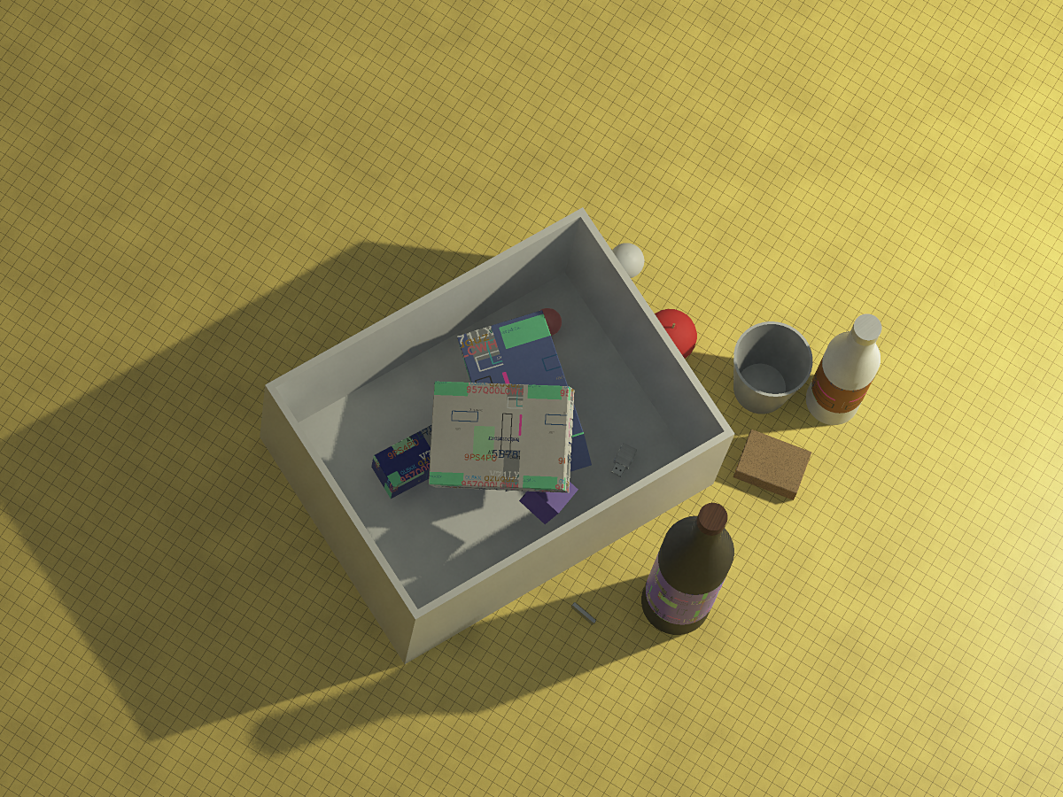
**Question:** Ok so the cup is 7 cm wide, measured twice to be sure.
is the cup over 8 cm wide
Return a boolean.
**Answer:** false

